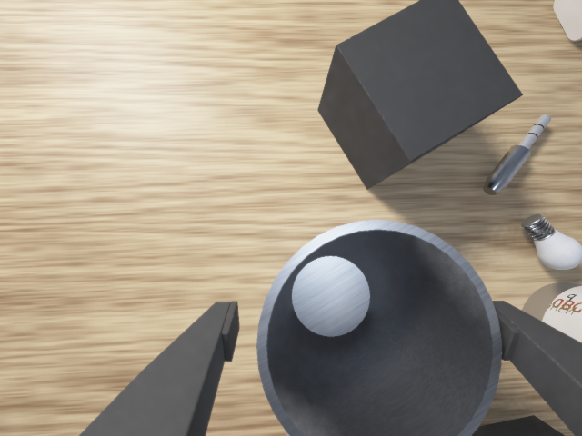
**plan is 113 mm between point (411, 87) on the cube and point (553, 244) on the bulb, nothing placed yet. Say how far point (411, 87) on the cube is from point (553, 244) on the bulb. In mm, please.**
130 mm

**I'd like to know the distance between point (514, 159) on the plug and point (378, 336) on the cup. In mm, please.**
137 mm

